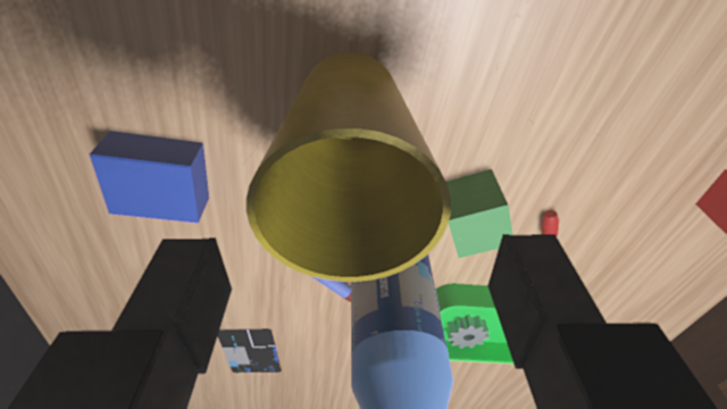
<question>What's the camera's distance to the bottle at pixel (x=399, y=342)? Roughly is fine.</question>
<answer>20 cm</answer>
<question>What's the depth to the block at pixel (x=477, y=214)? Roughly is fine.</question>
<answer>24 cm</answer>
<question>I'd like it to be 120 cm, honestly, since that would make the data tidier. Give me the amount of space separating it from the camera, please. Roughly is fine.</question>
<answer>24 cm</answer>
